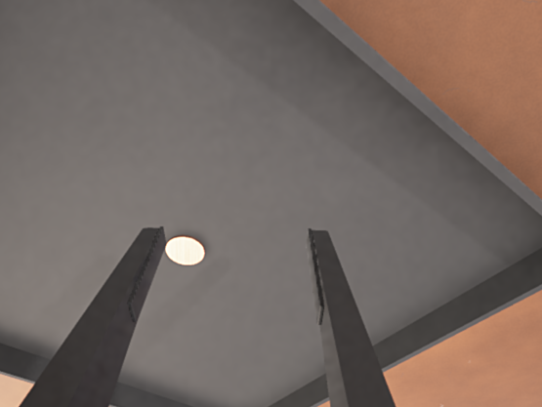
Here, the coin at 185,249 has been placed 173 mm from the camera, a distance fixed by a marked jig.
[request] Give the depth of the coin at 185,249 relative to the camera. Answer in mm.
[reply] 173
